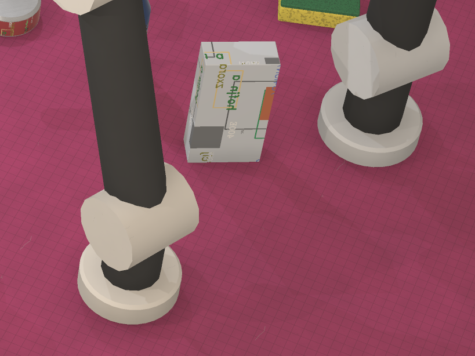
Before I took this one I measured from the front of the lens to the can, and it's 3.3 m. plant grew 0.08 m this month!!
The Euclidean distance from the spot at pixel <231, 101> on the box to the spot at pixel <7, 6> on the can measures 0.41 m.
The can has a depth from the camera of 3.3 m.
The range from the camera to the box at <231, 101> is 3.1 m.
